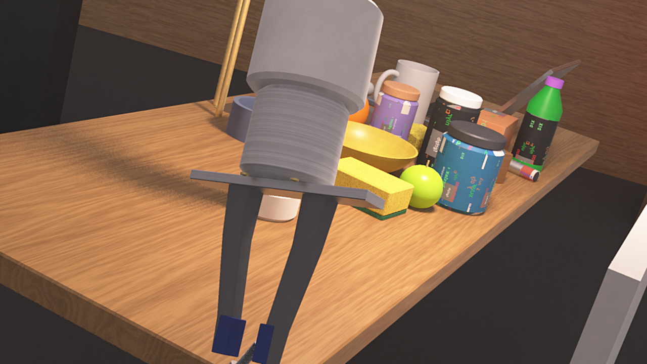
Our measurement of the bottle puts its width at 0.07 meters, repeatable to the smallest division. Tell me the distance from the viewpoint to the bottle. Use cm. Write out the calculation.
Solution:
True size = 7.0 cm (from the question)
Endpoints: (523, 116), (556, 128)
Size in the image = √((556 − 523)² + (128 − 116)²) = 35 px
Focal length ≈ 910 px
Distance = focal length × true size ÷ size in the image = 910 × 7.0 ÷ 35 = 182.0 cm
